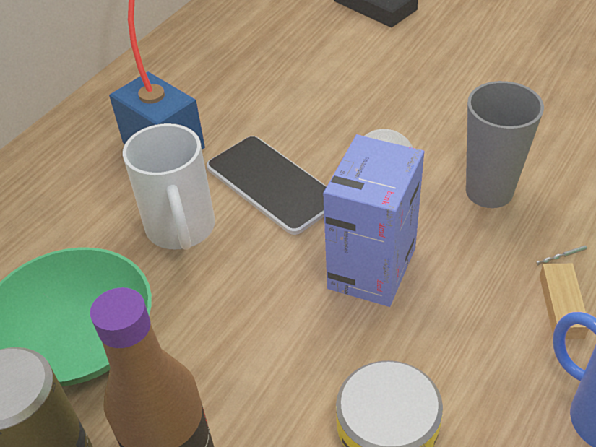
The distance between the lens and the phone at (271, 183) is 82.3 cm.
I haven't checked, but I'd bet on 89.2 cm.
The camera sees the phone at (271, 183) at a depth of 82.3 cm.
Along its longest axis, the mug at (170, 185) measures 12.3 cm.
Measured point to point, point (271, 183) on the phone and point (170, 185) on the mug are 14 cm apart.
